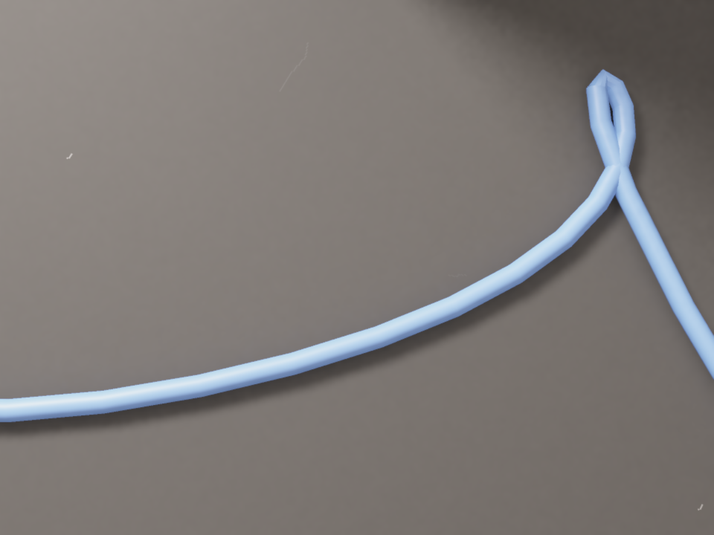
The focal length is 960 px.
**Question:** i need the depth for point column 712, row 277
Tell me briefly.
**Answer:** 9.8 in or so.

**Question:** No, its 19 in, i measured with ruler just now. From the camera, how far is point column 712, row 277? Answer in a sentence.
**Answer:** No need to estimate: it's 19 in.

